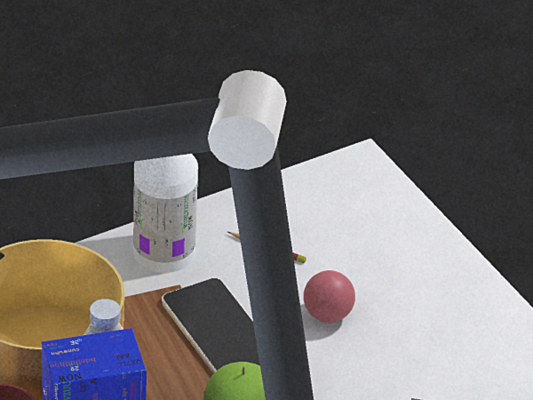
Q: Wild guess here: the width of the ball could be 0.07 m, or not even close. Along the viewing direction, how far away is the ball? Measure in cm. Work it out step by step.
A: Actual size: about 5.5 cm
Endpoints: (310, 278), (346, 314)
Apparent size = sqrt((346 - 310)^2 + (314 - 278)^2) = 51 px
Focal length: about 2780 px
Distance = focal length * actual size / apparent size = 2780 * 5.5 / 51 = 299.8 cm
